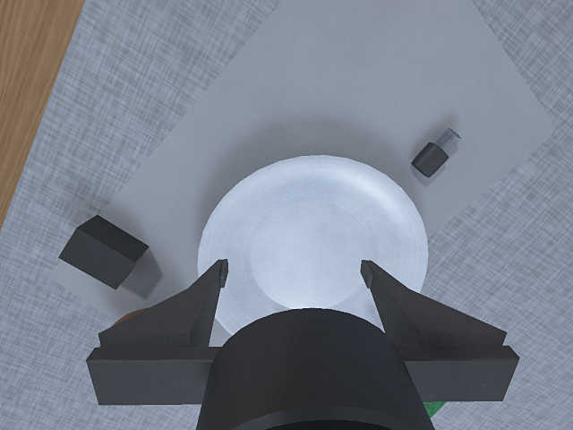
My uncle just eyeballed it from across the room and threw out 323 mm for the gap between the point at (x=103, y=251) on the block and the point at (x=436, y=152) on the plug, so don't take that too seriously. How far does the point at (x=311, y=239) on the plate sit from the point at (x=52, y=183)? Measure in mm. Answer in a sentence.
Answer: My estimate is 198 mm.
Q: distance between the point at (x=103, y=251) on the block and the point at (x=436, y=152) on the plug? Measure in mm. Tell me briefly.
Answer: Approximately 247 mm.
